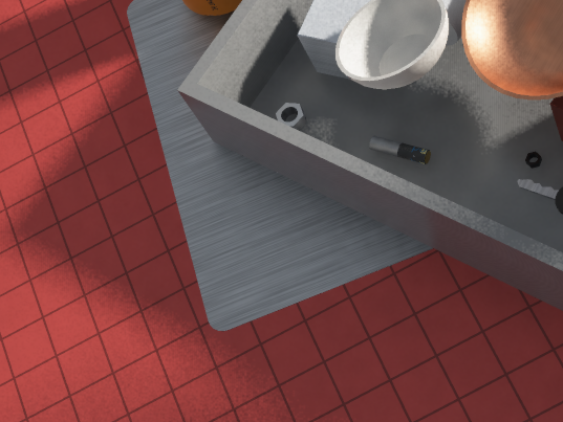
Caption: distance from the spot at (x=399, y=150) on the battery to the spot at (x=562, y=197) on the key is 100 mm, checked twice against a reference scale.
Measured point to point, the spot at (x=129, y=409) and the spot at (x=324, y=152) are 186 mm apart.
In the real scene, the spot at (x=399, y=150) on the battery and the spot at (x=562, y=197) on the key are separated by 100 mm, point to point.
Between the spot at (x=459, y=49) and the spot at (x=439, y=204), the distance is 148 mm.
